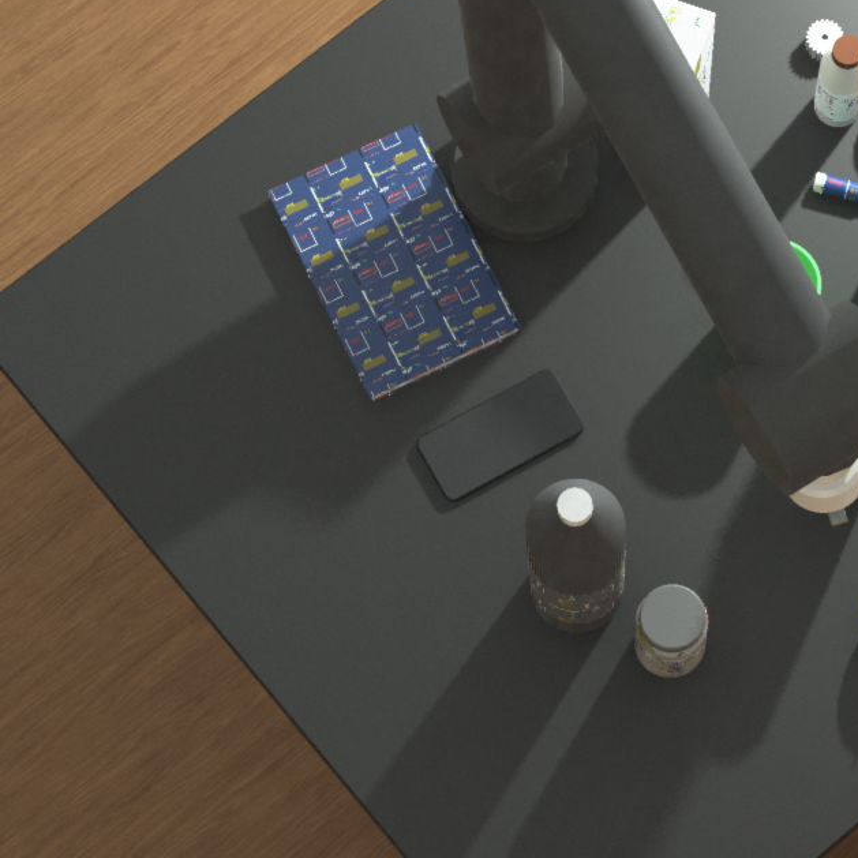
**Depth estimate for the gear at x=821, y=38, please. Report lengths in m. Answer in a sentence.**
It's about 3.36 m away.

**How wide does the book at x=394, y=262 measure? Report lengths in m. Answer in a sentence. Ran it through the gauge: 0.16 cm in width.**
0.16 cm can't be right. It looks like about 0.16 m.

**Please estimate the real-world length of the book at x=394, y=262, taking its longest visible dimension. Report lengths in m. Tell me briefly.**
Around 0.23 m, longest side.

